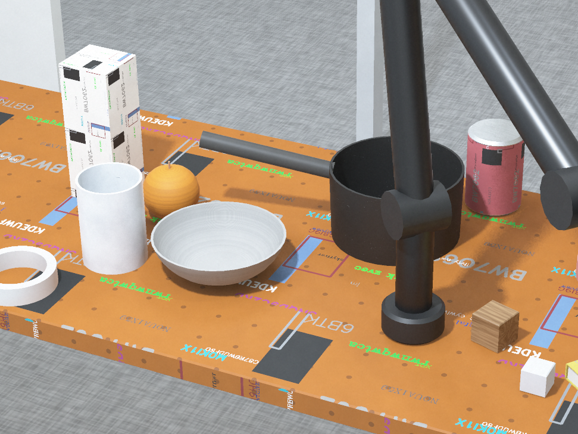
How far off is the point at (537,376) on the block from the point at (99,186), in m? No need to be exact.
Estimated: 0.6 m.

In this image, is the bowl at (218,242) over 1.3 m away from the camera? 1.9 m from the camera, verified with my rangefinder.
yes

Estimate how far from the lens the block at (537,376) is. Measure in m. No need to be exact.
That's 1.6 m.

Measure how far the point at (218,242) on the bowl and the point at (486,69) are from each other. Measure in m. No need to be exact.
It comes to 0.6 m.

